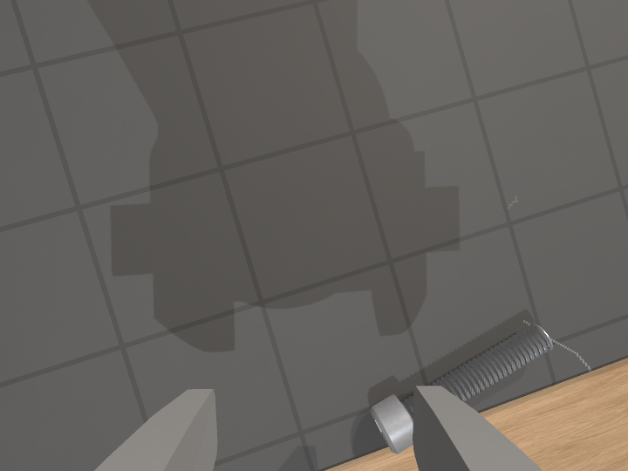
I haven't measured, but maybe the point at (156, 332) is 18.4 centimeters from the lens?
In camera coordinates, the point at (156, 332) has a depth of 14.1 centimeters.
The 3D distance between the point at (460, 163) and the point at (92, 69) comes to 12.1 centimeters.
